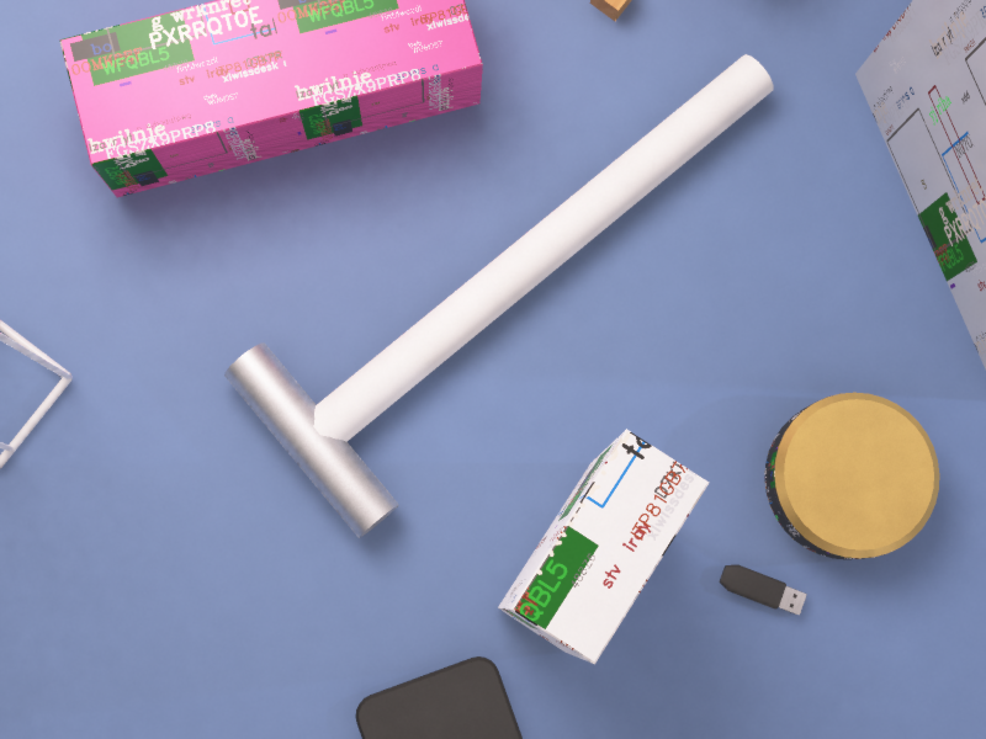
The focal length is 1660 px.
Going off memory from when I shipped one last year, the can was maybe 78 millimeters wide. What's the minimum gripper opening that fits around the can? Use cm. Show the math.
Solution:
Distance from the camera: about 85.0 cm
Endpoints: (776, 515), (928, 439)
Size in the image = sqrt((928 - 776)^2 + (515 - 439)^2) = 170 px
Actual size = distance from the camera * size in the image / focal length = 85.0 * 170 / 1660 = 8.7 cm
